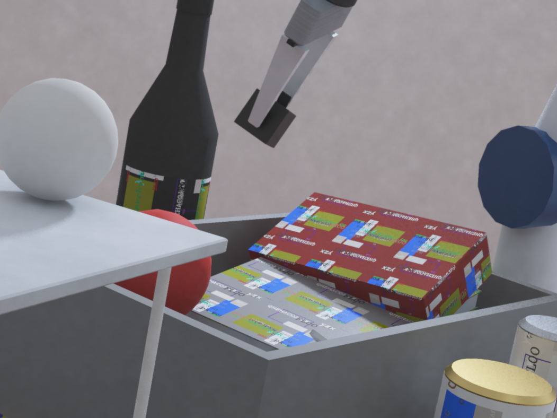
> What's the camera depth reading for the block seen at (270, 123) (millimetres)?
1592 mm.
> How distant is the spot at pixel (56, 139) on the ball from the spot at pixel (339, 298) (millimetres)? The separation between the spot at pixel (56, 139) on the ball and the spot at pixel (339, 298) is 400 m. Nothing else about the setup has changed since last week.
Roughly 404 mm. The 400 m figure must have the wrong number or unit.
